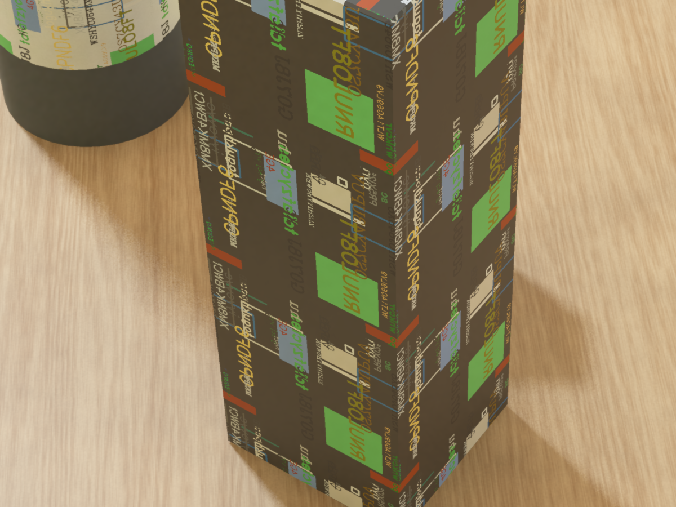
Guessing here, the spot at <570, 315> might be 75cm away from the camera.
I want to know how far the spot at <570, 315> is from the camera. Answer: 72.2cm
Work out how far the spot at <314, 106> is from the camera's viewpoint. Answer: 54.1cm
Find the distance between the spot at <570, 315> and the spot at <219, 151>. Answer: 19cm
